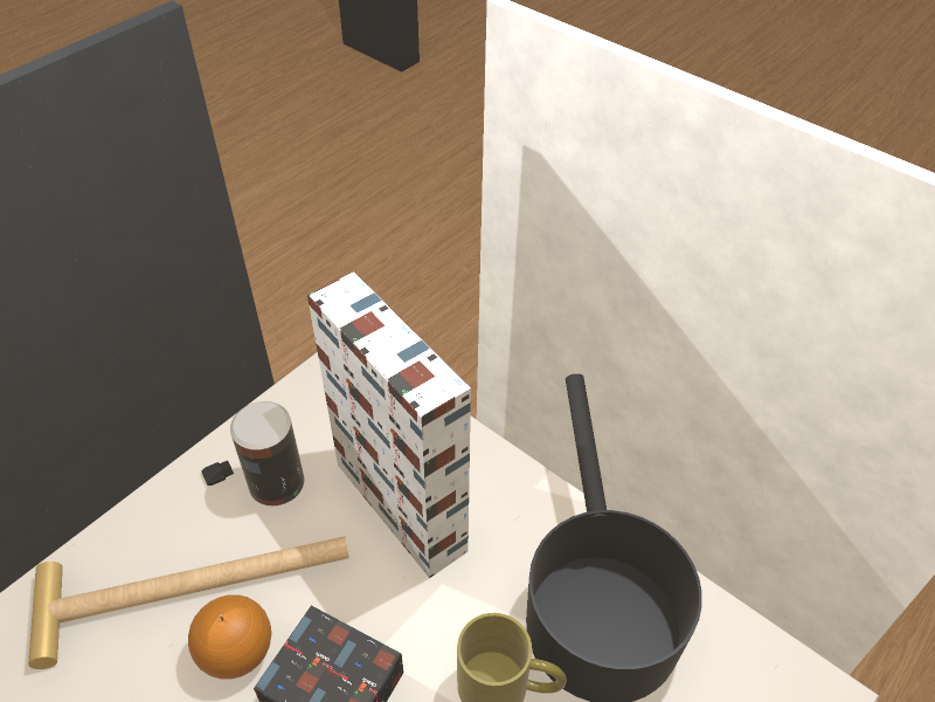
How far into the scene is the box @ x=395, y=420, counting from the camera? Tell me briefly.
Looks like 31.9 inches.

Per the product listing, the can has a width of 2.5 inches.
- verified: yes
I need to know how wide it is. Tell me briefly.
2.5 inches

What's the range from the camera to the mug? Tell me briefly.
Depth: 35.1 inches.

